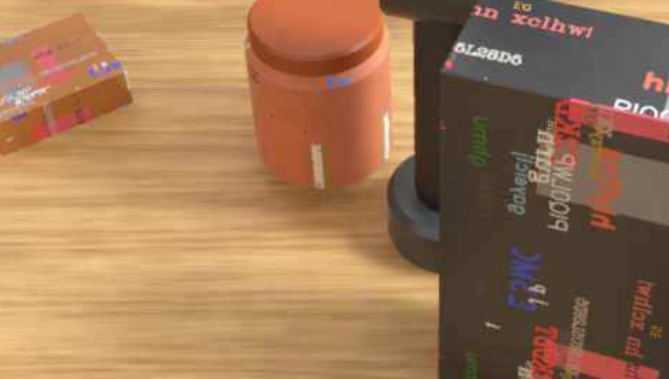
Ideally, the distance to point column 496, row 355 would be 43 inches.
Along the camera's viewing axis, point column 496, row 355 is 23.5 inches out.
